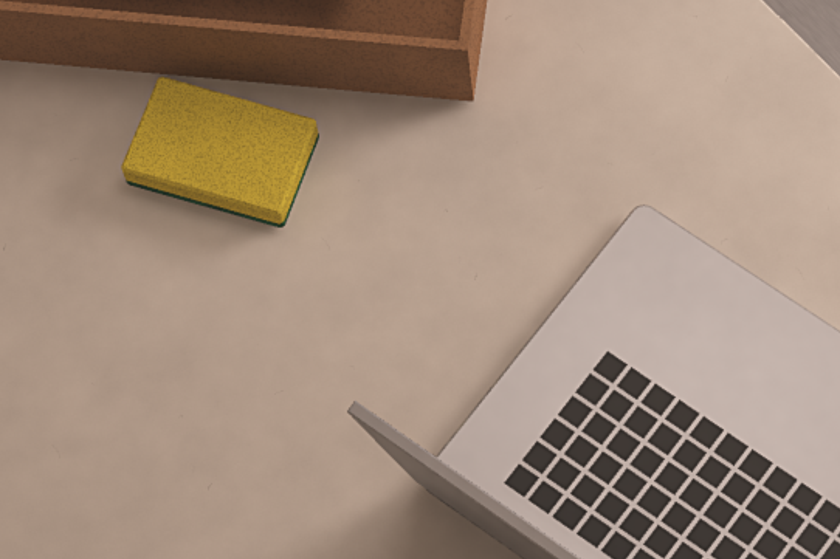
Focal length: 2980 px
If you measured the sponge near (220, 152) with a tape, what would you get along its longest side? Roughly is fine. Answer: 12 cm
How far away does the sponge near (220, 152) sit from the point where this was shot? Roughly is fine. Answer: 197 cm
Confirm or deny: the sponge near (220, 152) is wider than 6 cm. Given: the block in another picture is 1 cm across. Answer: Yes
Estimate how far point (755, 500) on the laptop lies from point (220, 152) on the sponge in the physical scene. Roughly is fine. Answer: 42 cm
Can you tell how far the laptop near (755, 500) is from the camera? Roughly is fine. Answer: 188 cm
